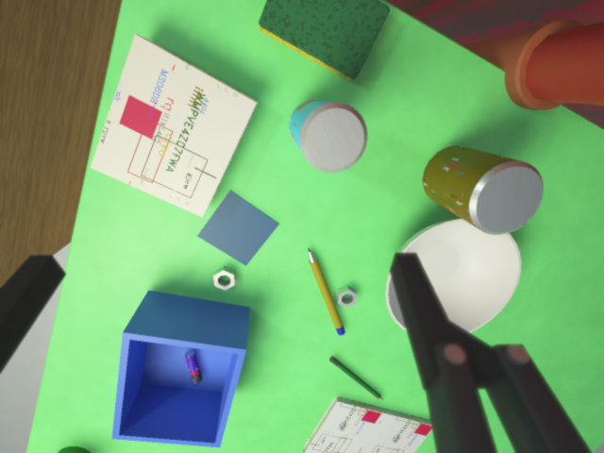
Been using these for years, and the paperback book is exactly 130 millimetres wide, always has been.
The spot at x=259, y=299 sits 449 millimetres from the camera.
